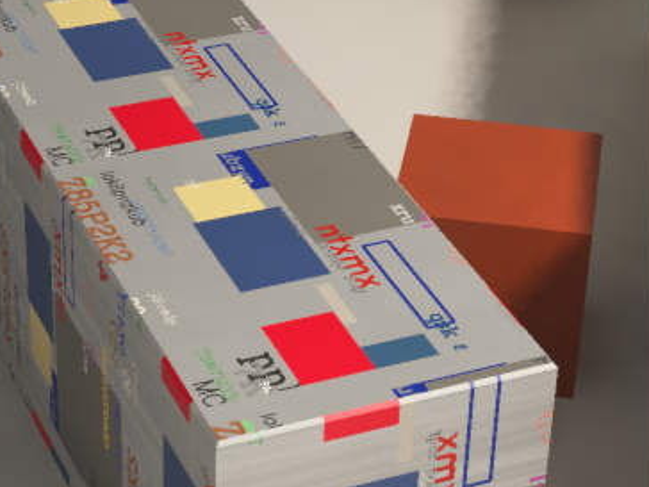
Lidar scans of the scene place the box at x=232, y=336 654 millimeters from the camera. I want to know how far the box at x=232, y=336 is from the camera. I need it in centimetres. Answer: That's 65.4 cm.
